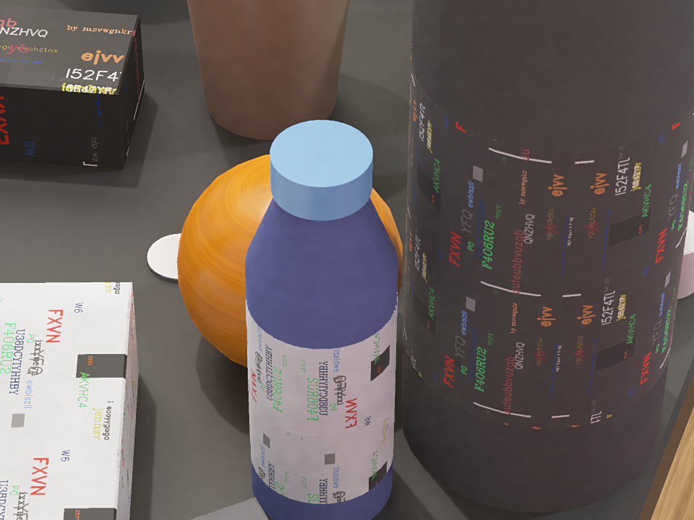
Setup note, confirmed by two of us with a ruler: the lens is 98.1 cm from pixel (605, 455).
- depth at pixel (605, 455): 98.1 cm.
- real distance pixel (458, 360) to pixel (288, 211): 10.7 cm.
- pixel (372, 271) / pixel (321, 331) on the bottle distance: 2.9 cm.
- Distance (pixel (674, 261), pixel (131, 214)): 29.3 cm.
